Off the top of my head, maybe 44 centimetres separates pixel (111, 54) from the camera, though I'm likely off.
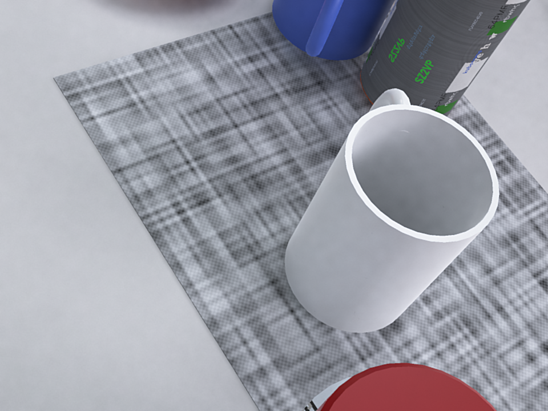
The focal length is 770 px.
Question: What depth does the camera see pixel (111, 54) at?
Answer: 47.2 centimetres

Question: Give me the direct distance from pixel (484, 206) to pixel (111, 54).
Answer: 24.5 centimetres

